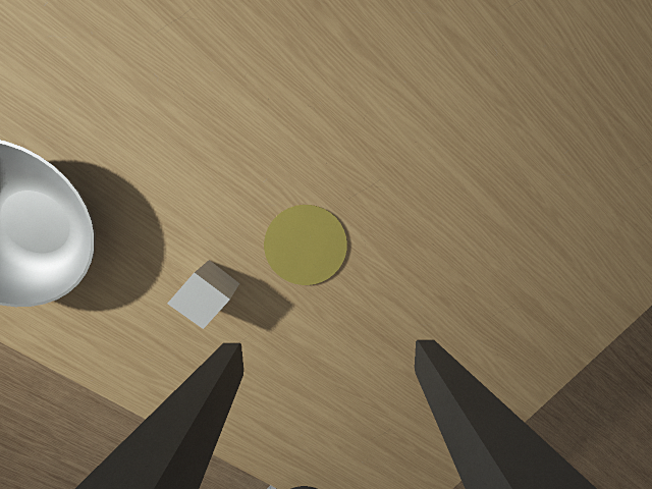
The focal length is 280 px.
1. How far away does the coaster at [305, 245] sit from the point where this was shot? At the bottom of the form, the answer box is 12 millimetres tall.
About 348 millimetres.
